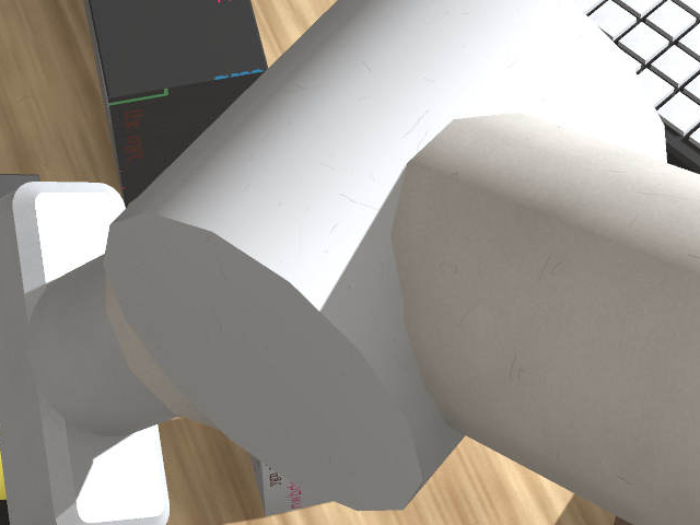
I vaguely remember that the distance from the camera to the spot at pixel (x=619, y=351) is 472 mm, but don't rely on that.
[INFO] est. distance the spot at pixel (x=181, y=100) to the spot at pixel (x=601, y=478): 453 mm.
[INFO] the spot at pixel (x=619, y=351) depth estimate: 357 mm.
